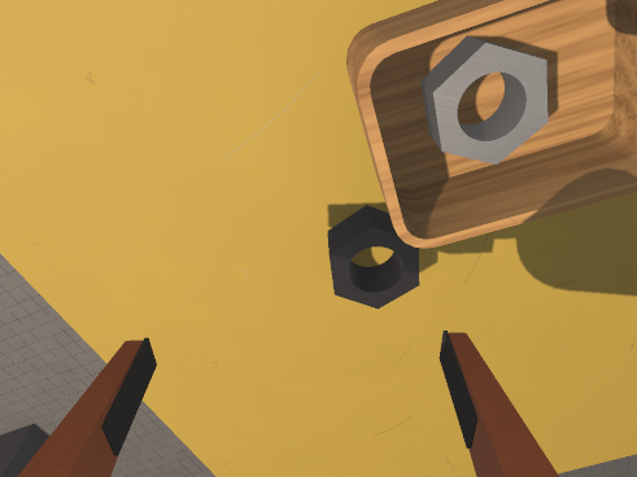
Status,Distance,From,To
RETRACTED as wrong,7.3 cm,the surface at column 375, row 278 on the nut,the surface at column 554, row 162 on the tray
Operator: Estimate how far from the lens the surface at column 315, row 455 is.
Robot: 29.6 cm
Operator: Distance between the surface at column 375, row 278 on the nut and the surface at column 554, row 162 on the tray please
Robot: 9 cm
